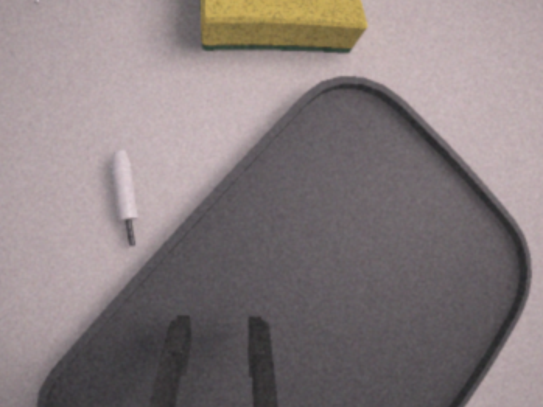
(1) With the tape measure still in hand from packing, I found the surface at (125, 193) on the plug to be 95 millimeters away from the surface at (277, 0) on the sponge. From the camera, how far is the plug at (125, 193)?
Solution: Around 131 millimeters.
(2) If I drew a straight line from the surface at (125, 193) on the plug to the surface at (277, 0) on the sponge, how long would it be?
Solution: 95 millimeters.
